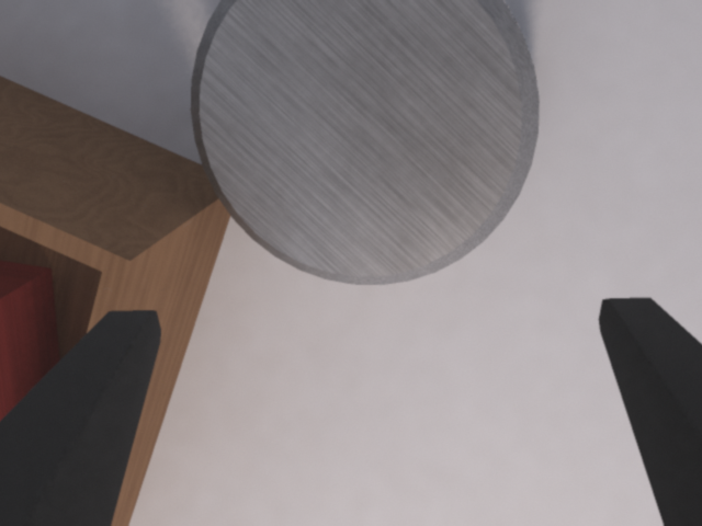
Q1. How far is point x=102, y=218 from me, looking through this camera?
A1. approximately 16.2cm

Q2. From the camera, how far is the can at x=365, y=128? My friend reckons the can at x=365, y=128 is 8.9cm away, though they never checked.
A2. approximately 16.4cm

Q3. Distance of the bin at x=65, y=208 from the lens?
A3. approximately 16cm

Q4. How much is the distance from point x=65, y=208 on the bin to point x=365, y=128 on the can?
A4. approximately 7.1cm

